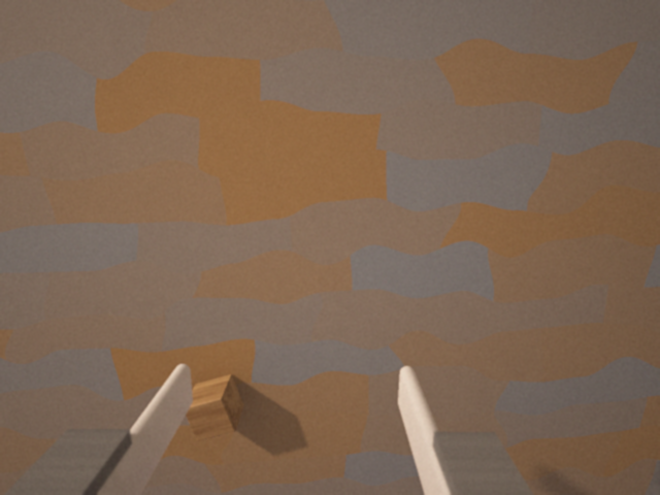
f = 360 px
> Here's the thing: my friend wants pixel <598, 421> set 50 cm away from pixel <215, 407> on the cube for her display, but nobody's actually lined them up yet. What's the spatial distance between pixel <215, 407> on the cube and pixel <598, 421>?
Going straight from pixel <215, 407> on the cube to pixel <598, 421> covers 26.3 cm.
